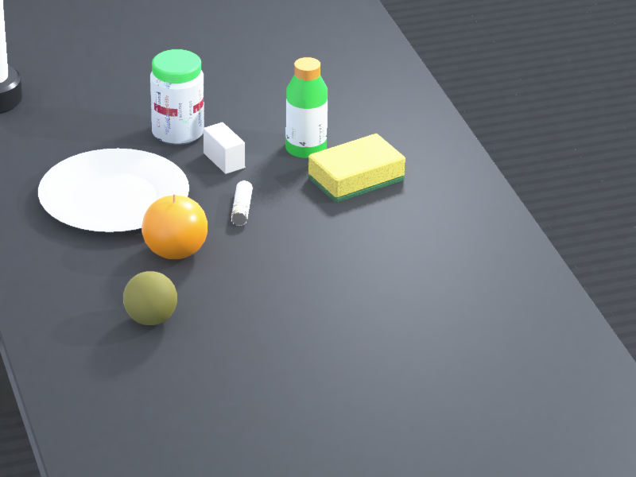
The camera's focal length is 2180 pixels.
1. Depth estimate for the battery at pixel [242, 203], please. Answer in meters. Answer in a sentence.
Seen from the camera, the battery at pixel [242, 203] lies at a depth of 2.46 m.
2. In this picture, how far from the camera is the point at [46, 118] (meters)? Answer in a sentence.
The camera is separated from the point at [46, 118] by 2.63 m.
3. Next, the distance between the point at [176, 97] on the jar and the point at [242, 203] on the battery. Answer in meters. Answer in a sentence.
The straight-line distance between the point at [176, 97] on the jar and the point at [242, 203] on the battery is 0.17 m.
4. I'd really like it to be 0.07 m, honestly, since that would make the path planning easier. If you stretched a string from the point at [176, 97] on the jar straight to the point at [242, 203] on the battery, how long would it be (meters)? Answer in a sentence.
A string stretched from the point at [176, 97] on the jar to the point at [242, 203] on the battery would measure 0.17 m.
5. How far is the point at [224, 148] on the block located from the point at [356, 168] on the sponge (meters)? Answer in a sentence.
A string stretched from the point at [224, 148] on the block to the point at [356, 168] on the sponge would measure 0.16 m.
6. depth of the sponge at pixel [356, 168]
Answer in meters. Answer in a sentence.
The camera sees the sponge at pixel [356, 168] at a depth of 2.49 m.
